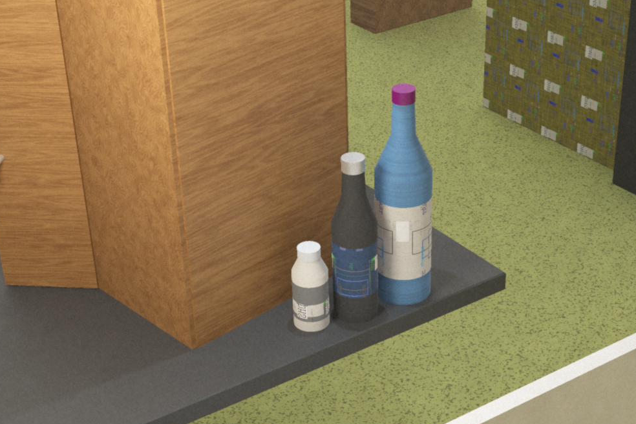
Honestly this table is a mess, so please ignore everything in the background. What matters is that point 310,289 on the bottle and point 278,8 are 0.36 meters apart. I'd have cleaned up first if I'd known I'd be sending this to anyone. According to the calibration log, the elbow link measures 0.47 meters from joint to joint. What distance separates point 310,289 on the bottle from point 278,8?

0.36 meters.

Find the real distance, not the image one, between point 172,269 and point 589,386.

~0.53 meters.

